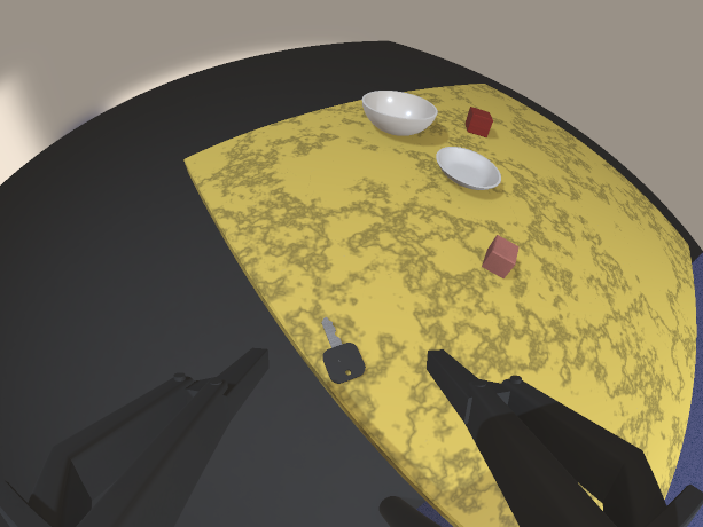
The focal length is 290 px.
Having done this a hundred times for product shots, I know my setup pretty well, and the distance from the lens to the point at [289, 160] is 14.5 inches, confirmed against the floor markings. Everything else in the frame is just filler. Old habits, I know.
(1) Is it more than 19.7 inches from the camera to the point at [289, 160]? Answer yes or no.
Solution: No
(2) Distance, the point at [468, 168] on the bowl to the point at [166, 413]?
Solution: Around 17.1 inches
